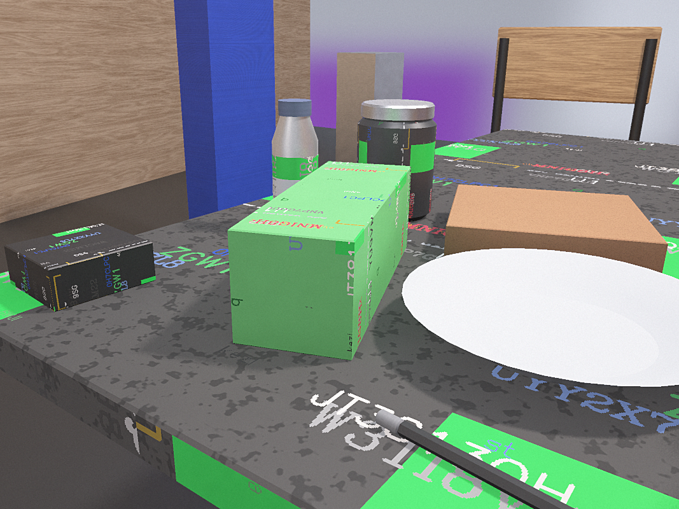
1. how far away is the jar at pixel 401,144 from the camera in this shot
570 mm
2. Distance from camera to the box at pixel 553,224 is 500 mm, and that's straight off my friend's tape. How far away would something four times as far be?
2000 mm
